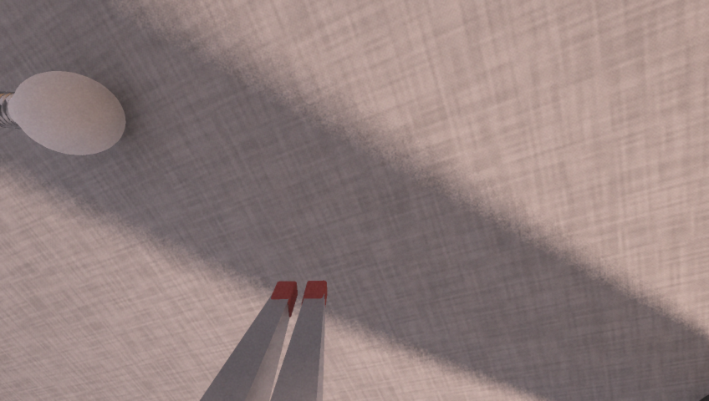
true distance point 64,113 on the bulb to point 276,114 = 3 inches.
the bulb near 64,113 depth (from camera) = 5 inches.
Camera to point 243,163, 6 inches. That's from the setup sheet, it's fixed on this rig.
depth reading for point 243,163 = 6 inches.
